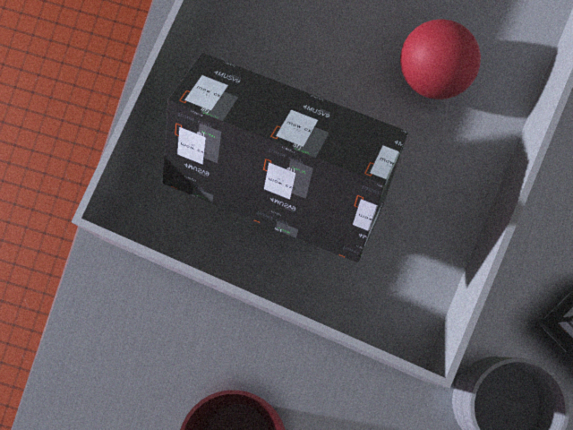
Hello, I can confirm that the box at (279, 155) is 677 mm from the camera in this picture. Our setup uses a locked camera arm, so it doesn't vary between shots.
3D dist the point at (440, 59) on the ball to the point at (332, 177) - 170 mm
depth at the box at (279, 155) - 677 mm
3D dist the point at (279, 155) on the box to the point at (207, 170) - 70 mm
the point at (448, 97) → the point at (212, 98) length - 221 mm
